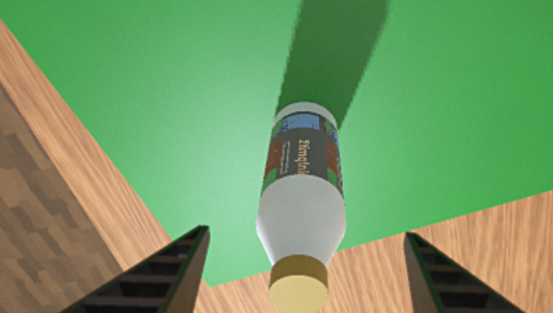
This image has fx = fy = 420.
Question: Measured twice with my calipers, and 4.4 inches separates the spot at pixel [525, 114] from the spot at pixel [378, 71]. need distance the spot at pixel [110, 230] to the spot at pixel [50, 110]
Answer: 4.5 inches

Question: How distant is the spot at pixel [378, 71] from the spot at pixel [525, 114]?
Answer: 4.4 inches

